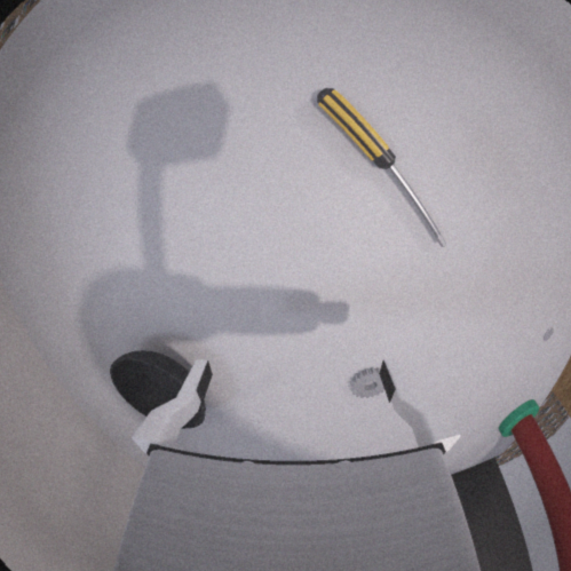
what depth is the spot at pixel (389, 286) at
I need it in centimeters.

about 17.4 cm

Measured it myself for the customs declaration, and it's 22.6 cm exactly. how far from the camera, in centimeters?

22.6 cm

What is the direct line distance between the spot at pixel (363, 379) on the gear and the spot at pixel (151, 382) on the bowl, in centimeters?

about 29.6 cm

